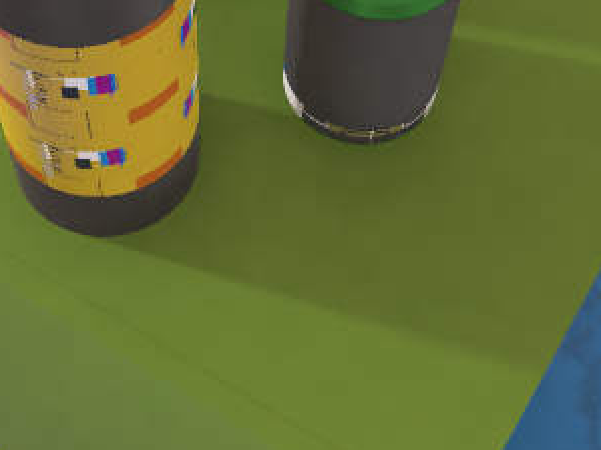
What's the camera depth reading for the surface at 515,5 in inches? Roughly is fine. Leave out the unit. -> 27
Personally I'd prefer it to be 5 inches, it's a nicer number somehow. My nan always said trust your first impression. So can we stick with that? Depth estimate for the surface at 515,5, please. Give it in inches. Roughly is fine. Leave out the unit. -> 27
